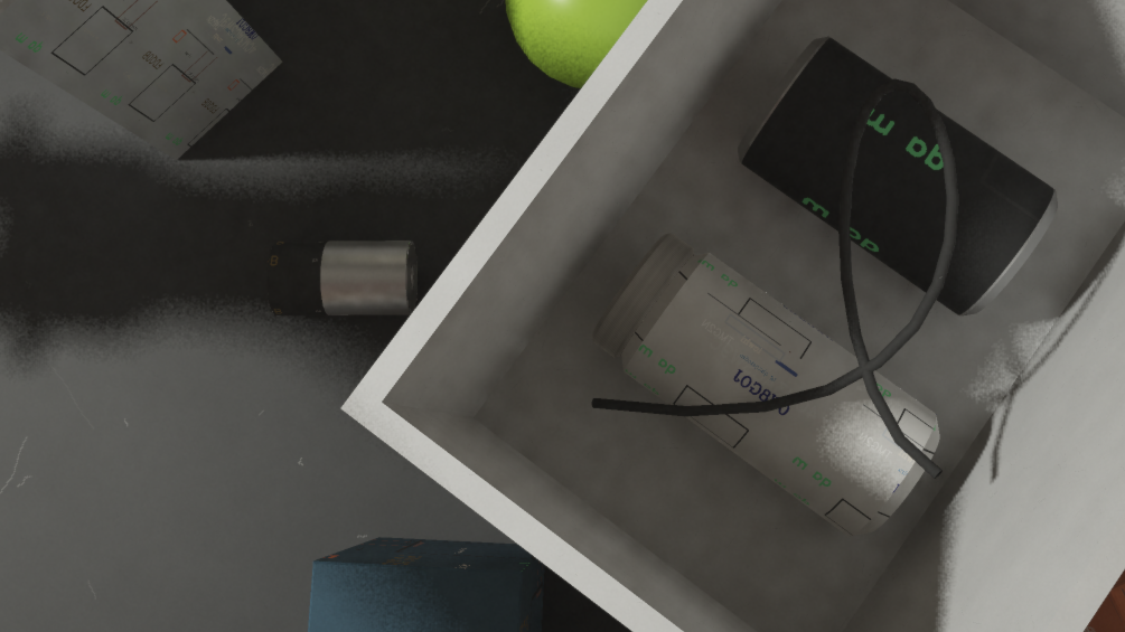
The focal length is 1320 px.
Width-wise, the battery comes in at 32mm.
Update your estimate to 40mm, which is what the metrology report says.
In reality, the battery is 40mm wide.
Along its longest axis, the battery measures 82mm.
